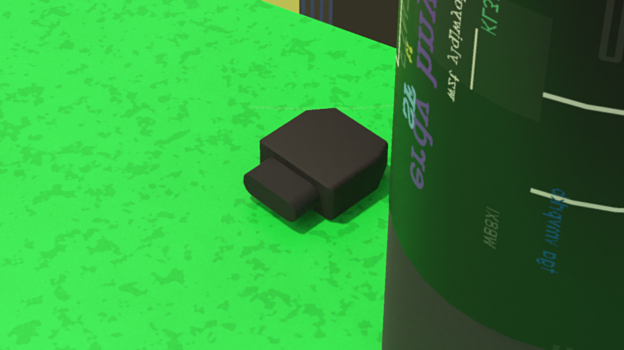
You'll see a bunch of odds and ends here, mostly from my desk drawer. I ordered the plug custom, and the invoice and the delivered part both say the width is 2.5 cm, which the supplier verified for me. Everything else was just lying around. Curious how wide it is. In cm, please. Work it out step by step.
True size = 2.5 cm, as given
Answer: 2.5 cm
